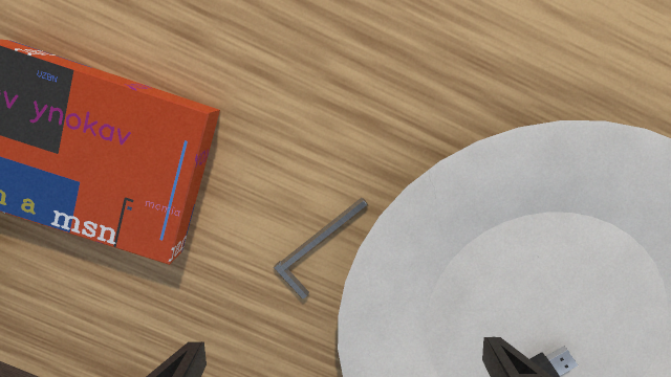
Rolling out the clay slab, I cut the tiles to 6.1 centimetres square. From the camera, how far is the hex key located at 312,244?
25.5 centimetres
